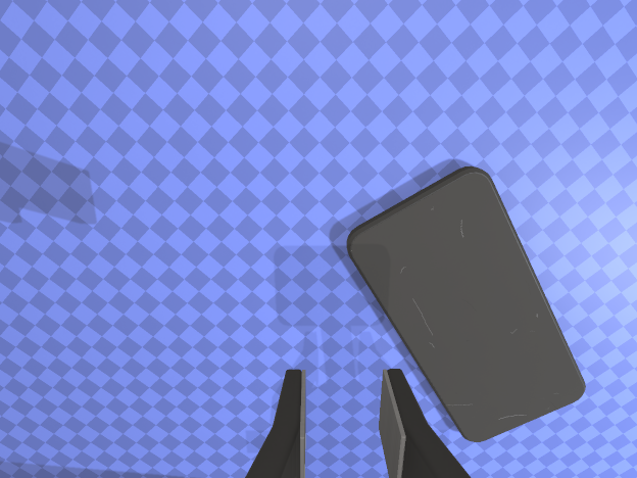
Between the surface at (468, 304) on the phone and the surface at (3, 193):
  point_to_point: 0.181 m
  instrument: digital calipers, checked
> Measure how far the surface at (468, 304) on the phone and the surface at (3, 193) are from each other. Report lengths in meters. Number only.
0.181
